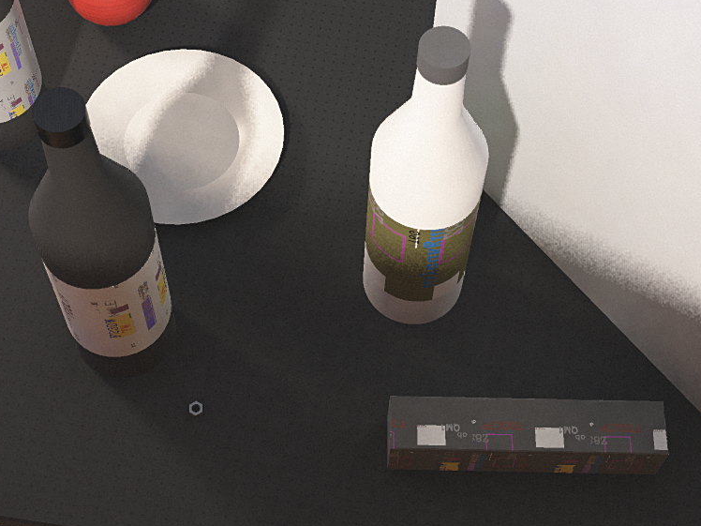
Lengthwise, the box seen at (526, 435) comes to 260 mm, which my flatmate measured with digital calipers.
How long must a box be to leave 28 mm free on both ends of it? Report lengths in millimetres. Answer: Going by the figure you gave, it's 316 mm.
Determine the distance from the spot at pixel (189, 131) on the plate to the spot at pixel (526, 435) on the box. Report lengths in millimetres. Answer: 501 mm
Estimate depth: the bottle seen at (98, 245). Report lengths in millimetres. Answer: The camera is 1125 mm from the bottle seen at (98, 245).
